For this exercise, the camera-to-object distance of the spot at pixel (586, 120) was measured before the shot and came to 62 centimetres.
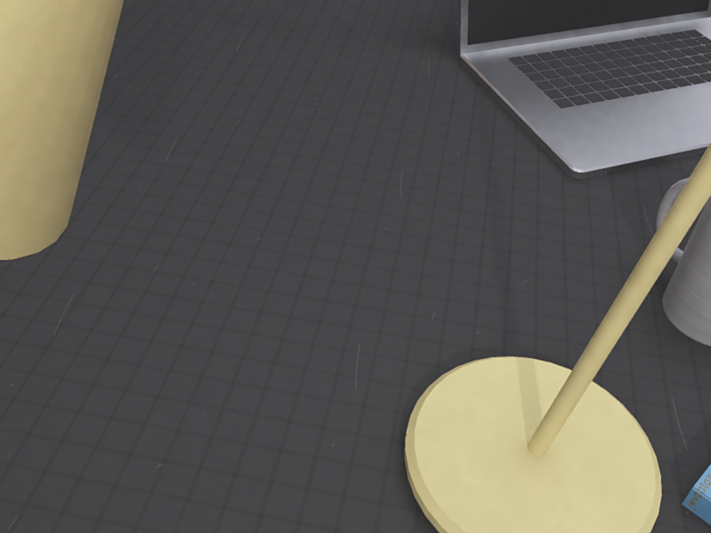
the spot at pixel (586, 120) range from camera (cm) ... 62
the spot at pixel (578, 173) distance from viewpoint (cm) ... 56.9
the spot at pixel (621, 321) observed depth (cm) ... 31.9
